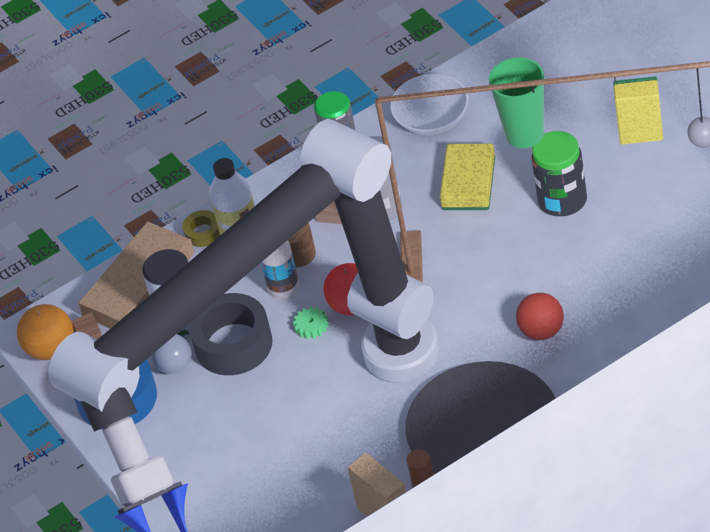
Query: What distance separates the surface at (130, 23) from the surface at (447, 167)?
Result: Around 1.72 m, point to point.
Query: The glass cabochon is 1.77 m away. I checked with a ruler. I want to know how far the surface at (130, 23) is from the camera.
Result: I'd say 6.22 m.
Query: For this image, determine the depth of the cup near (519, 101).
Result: 4.26 m, roughly.
